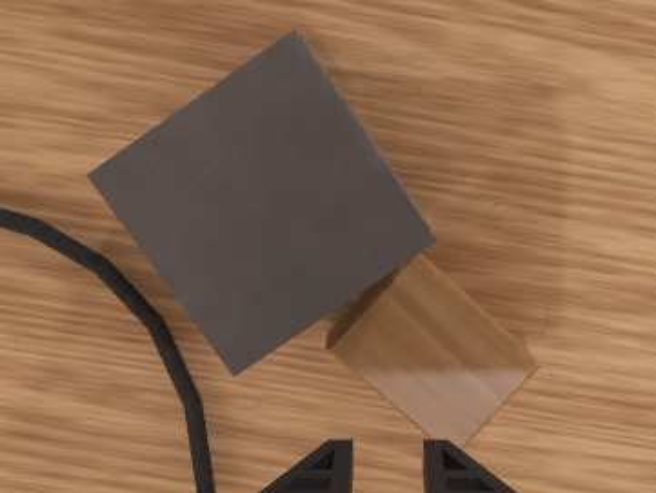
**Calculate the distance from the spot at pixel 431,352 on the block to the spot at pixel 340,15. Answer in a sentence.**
Going straight from the spot at pixel 431,352 on the block to the spot at pixel 340,15 covers 8.3 cm.

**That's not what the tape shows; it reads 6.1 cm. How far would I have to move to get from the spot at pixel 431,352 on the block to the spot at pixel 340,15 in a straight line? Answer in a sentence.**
The vector from the spot at pixel 431,352 on the block to the spot at pixel 340,15 has a length of 6.1 cm.

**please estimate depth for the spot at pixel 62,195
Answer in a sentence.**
The camera sees the spot at pixel 62,195 at a depth of 16.5 cm.

